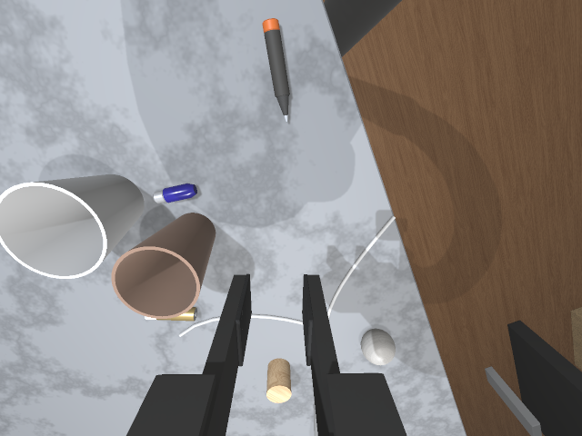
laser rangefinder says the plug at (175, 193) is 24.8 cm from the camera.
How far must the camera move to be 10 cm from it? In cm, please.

14.8

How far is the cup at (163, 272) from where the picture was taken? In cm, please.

23.7

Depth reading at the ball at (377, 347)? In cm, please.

30.1

